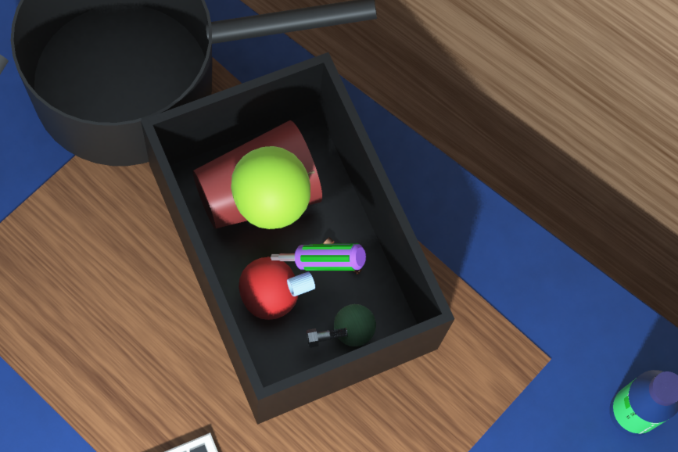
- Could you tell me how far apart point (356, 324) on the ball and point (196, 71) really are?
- Looks like 0.34 m.
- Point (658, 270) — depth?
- 1.62 m or so.
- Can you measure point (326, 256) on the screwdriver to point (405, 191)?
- The distance is about 0.18 m.
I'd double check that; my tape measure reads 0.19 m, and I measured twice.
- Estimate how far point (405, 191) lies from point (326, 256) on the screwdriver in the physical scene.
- 0.19 m
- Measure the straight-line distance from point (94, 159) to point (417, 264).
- I get 0.39 m.
